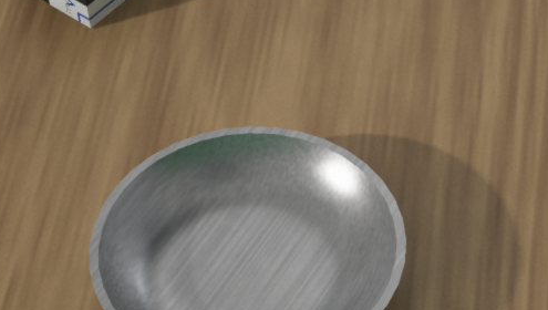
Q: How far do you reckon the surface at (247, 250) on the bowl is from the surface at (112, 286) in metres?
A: 0.047
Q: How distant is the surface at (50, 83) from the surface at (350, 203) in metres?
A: 0.126
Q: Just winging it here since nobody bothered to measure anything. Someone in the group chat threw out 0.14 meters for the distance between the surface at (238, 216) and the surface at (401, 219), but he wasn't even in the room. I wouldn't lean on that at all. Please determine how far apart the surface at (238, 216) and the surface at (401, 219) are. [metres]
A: 0.057
